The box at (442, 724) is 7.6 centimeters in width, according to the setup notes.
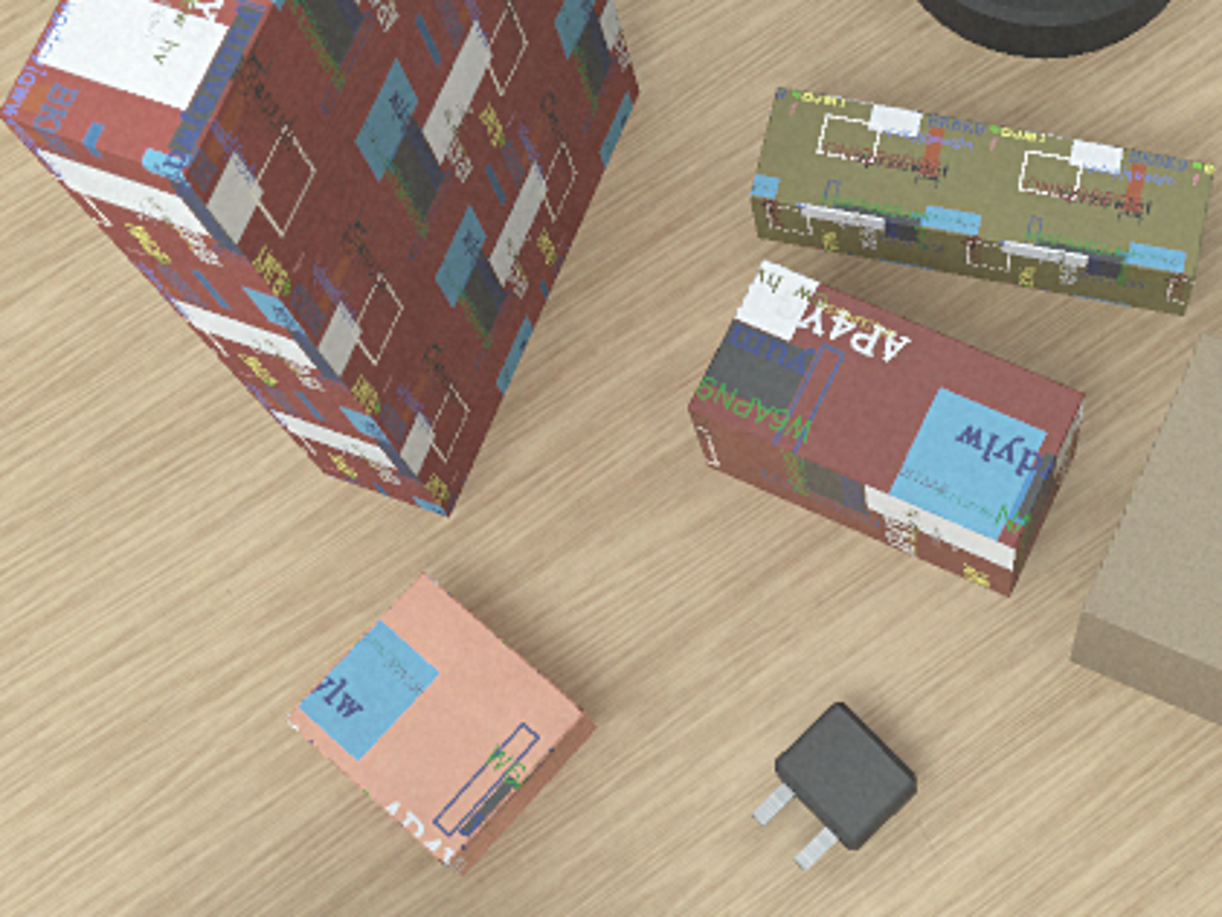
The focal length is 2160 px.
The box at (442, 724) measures 7.6 centimeters across.
